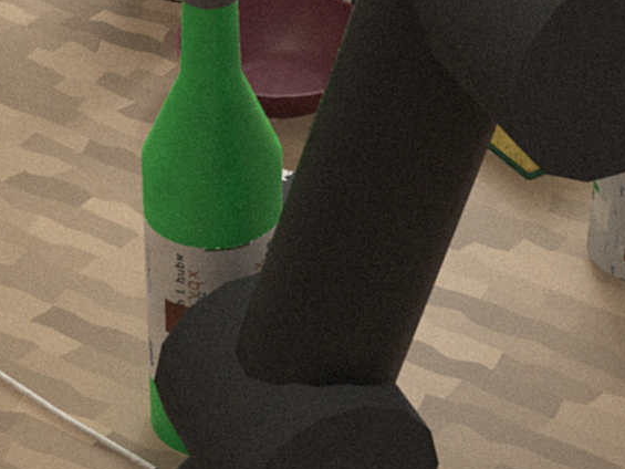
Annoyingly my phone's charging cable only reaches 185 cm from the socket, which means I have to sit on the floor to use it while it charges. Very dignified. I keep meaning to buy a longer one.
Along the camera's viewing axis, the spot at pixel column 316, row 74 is 159 cm out.
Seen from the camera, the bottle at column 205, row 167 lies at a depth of 115 cm.
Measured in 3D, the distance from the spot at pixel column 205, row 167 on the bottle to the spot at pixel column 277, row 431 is 16 cm.
